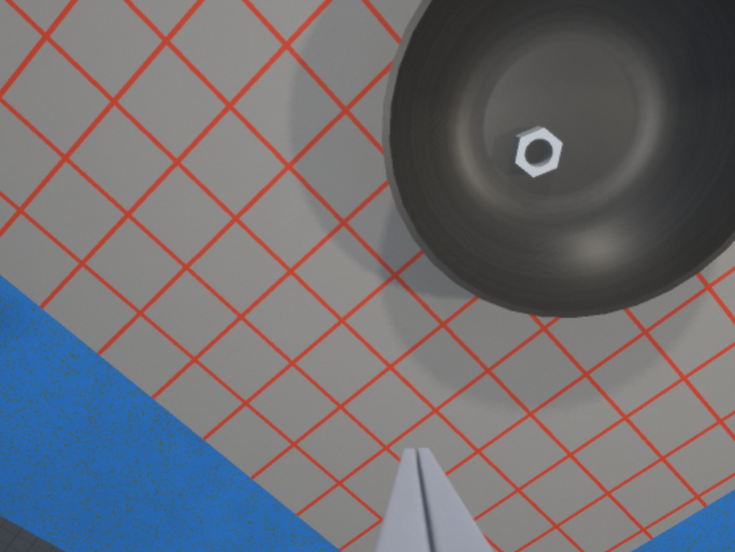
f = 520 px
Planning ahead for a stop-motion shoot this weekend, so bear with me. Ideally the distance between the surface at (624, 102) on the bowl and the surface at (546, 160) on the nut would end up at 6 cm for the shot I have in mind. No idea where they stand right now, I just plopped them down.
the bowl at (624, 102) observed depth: 23.3 cm
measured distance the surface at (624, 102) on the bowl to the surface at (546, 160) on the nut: 4.3 cm
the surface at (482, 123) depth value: 23.8 cm
